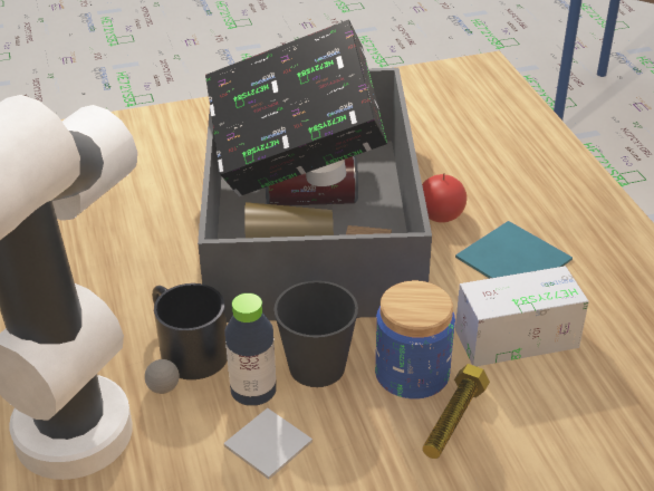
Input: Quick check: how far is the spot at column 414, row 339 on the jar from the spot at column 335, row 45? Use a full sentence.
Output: In the real scene, the spot at column 414, row 339 on the jar and the spot at column 335, row 45 are separated by 431 millimeters, point to point.
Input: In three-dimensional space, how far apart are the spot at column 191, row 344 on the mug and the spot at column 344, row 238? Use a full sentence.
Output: Between the spot at column 191, row 344 on the mug and the spot at column 344, row 238, the distance is 204 millimeters.
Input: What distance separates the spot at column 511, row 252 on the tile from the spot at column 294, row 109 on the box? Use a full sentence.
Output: The spot at column 511, row 252 on the tile and the spot at column 294, row 109 on the box are 328 millimeters apart.
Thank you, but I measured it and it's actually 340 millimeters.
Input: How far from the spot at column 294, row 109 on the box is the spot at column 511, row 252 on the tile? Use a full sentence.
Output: The vector from the spot at column 511, row 252 on the tile to the spot at column 294, row 109 on the box has a length of 340 millimeters.
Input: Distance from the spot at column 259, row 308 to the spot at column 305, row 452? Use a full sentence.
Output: From the spot at column 305, row 452 to the spot at column 259, row 308 it is 163 millimeters.
